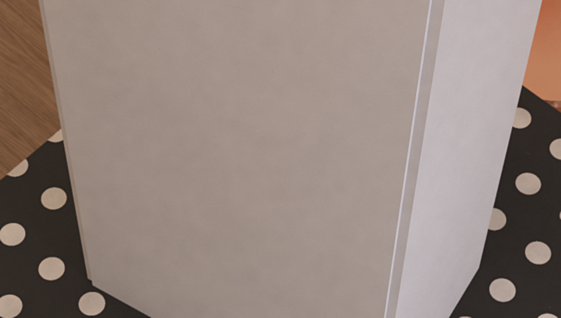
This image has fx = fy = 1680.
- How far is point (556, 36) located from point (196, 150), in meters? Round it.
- About 1.04 metres apart.
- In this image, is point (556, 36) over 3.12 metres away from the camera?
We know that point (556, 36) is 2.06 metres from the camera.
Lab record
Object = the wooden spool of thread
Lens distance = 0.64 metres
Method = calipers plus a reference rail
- No.
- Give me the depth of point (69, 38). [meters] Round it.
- The camera is 1.15 metres from point (69, 38).
